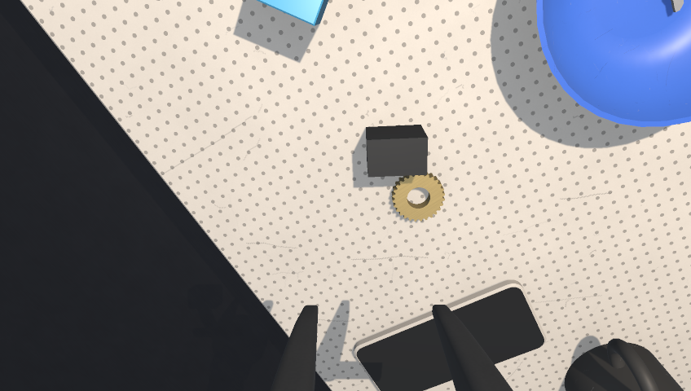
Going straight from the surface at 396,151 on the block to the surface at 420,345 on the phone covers 6.7 inches.
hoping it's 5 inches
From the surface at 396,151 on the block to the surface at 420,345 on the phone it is 6.7 inches.
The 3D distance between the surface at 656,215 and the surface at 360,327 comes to 9 inches.
